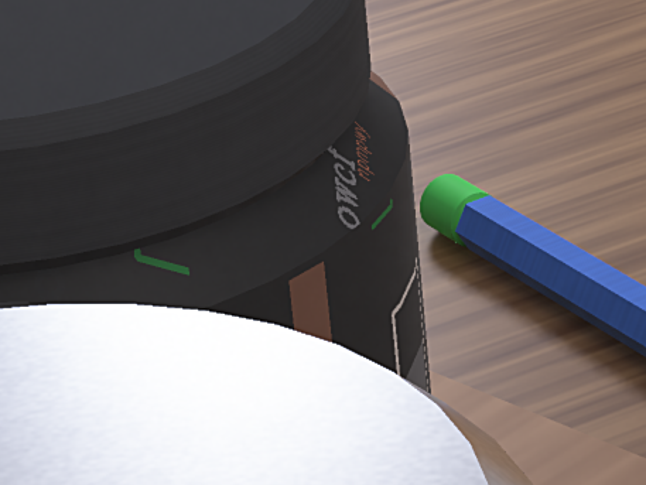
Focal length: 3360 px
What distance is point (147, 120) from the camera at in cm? Around 29.6 cm
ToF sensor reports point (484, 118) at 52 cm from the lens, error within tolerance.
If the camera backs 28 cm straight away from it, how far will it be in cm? 80 cm
